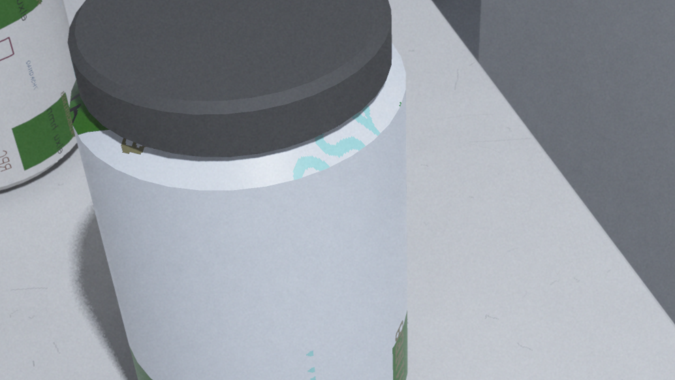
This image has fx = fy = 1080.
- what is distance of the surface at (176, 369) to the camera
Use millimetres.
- 282 mm
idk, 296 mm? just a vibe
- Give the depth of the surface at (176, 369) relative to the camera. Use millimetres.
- 282 mm
